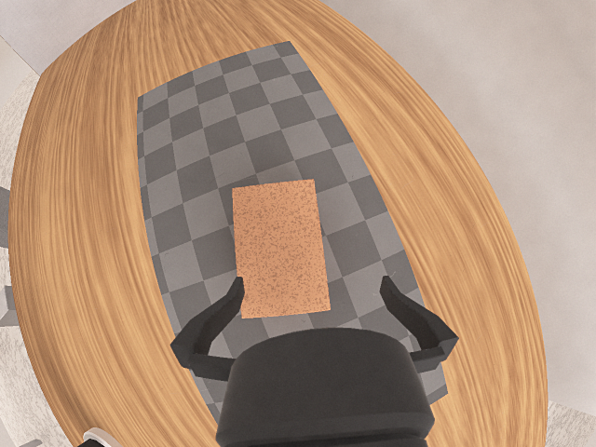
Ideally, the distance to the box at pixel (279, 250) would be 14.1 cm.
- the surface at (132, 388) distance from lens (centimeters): 18
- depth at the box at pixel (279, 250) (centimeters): 17.1
